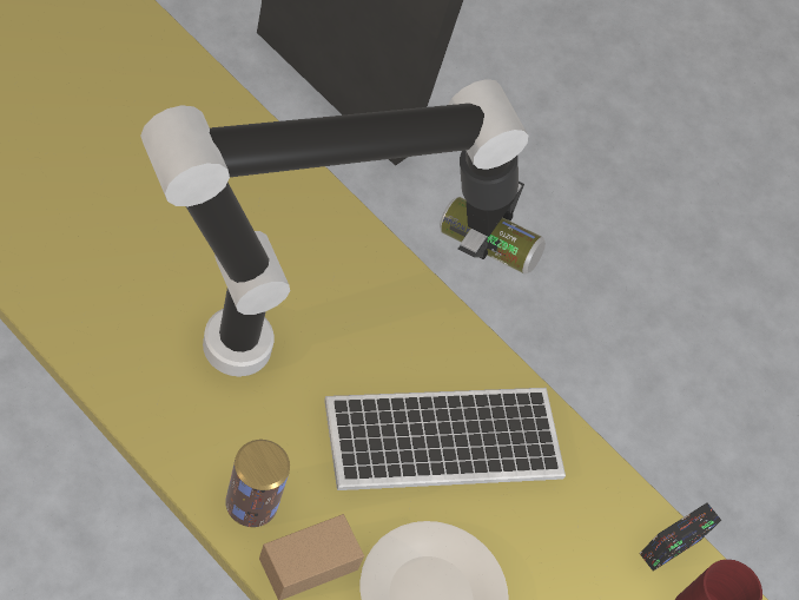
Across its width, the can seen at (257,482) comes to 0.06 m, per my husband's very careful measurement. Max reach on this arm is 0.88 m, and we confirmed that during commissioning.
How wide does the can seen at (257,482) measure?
0.06 m
